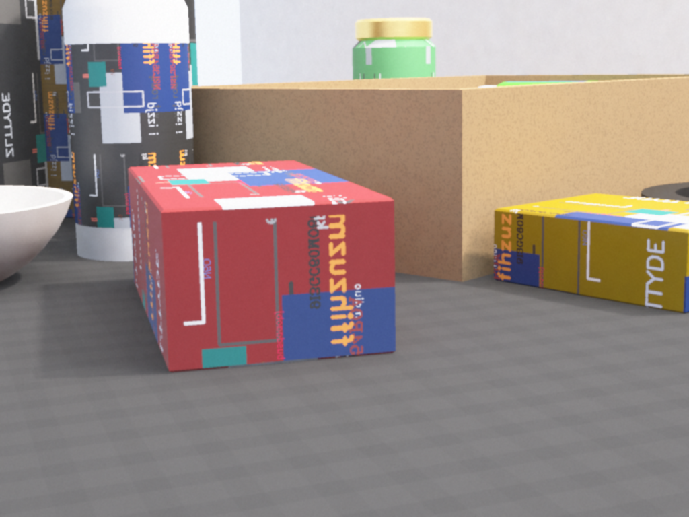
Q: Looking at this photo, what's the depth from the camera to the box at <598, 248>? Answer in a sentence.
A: The camera depth at the box at <598, 248> is 39.4 cm.
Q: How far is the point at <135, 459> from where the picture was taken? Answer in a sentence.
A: In camera coordinates, the point at <135, 459> has a depth of 24.4 cm.
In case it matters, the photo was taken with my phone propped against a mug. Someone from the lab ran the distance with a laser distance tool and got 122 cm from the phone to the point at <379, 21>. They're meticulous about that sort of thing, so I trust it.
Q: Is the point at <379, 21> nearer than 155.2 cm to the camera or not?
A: yes
